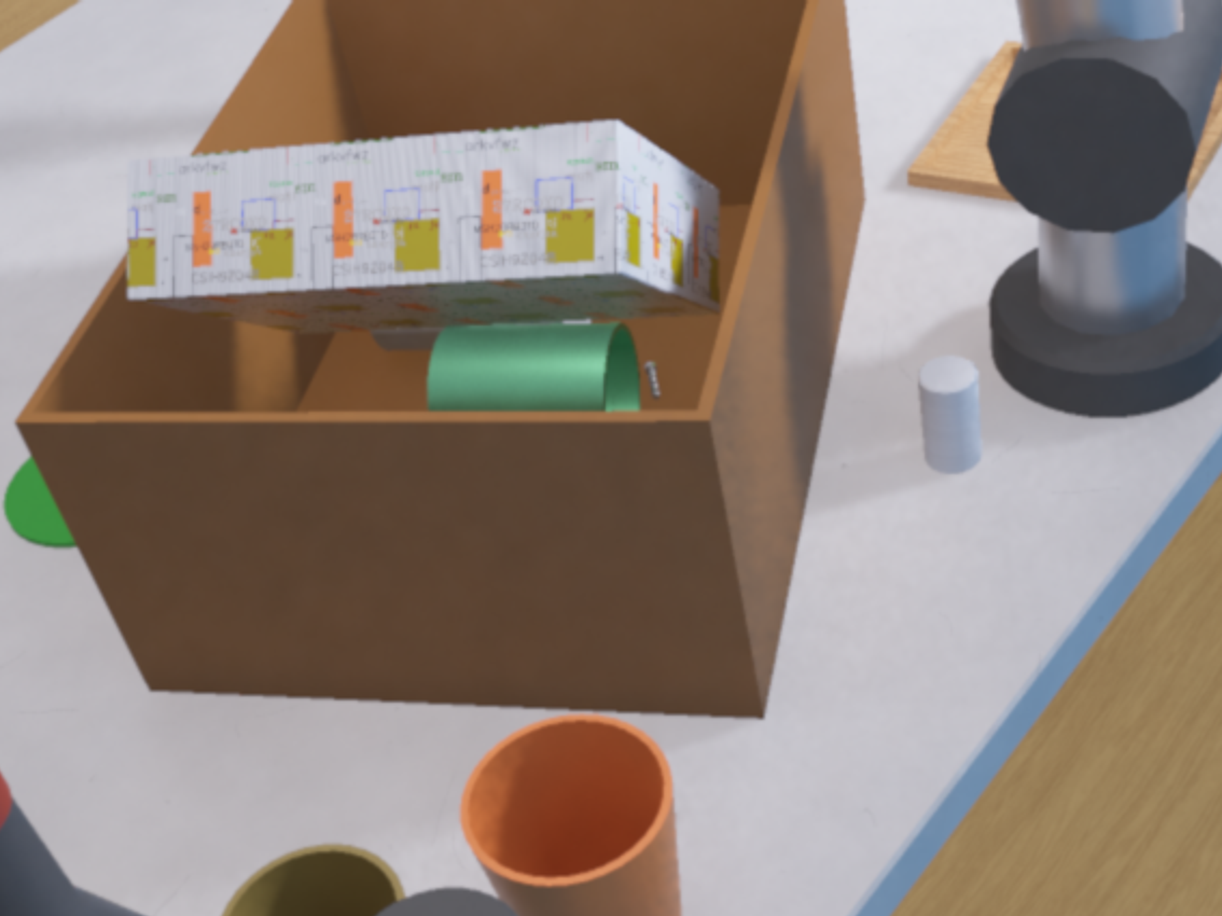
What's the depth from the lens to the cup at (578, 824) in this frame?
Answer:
About 0.72 m
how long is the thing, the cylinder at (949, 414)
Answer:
About 0.057 m
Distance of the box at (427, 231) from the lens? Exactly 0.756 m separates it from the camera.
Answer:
0.756 m
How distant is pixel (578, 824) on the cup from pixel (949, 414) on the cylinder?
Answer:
About 0.289 m
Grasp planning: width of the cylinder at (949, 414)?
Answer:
About 0.027 m
